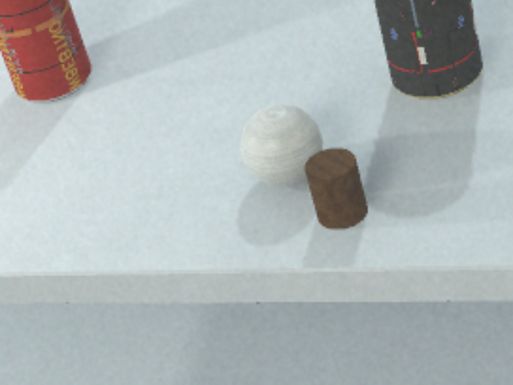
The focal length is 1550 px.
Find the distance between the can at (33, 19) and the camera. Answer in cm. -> Around 122 cm.
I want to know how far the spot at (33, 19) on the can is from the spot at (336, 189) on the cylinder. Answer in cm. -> Around 32 cm.
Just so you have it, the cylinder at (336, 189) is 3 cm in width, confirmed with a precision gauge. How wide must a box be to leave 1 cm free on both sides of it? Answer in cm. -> 5 cm.
